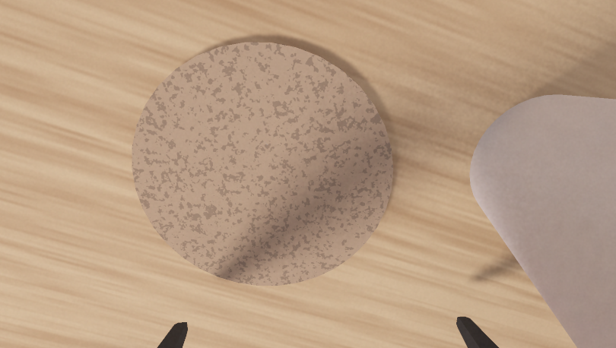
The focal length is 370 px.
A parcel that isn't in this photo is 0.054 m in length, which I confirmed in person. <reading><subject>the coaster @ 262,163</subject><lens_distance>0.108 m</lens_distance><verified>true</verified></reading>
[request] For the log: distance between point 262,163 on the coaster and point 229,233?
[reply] It comes to 0.026 m.
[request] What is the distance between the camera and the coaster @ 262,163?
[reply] That's given as 0.108 m.
